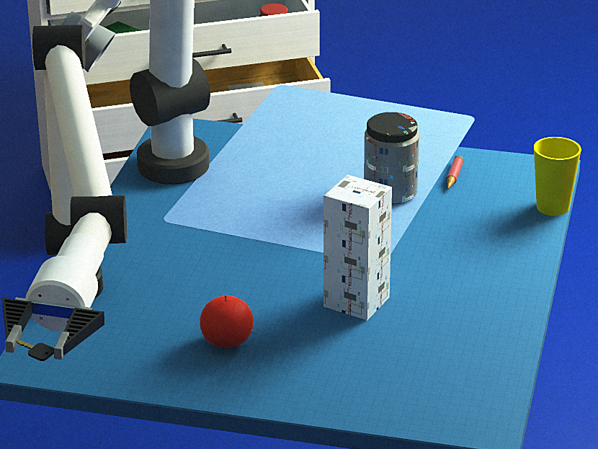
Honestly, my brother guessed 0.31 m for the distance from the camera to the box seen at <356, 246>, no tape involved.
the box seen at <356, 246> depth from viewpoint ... 2.55 m
